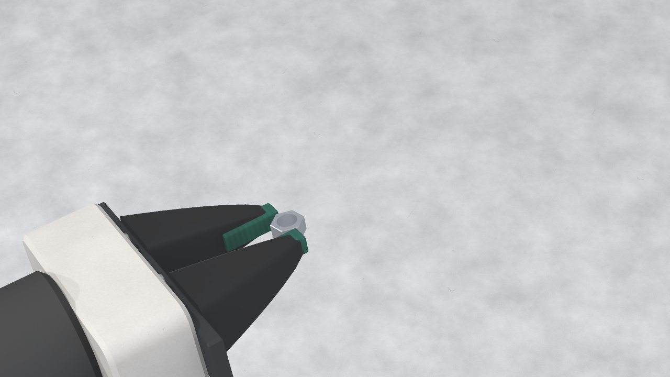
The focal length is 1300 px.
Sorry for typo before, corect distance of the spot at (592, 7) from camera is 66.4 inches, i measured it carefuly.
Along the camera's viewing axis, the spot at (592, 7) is 66.4 inches out.
